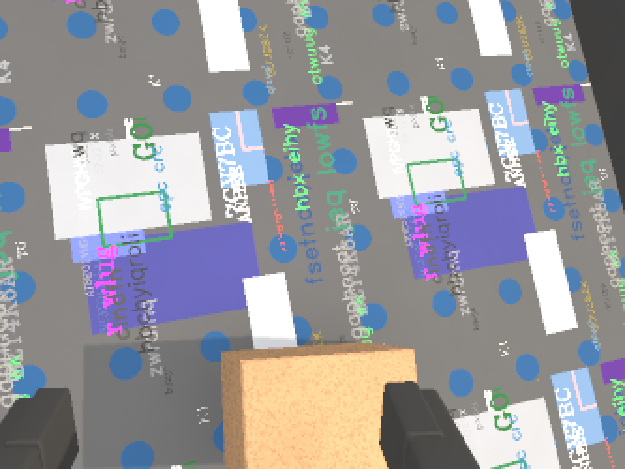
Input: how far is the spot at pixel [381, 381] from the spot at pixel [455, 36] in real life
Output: ~0.203 meters
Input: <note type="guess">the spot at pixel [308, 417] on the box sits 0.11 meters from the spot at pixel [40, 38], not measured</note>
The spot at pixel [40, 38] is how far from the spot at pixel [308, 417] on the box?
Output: ~0.205 meters
